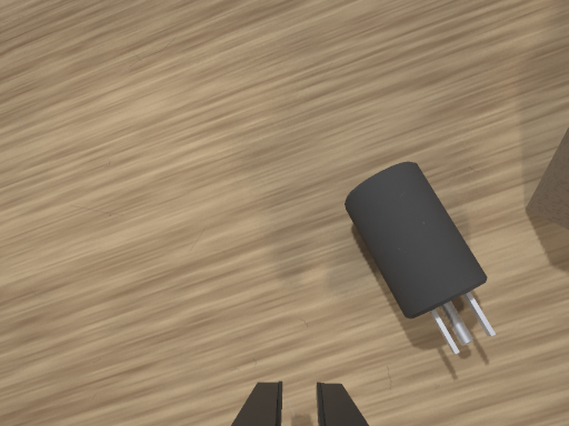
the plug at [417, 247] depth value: 14.9 centimeters.
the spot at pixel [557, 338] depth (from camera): 16.9 centimeters.
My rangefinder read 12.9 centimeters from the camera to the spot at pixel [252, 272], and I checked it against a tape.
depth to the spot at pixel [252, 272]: 12.9 centimeters.
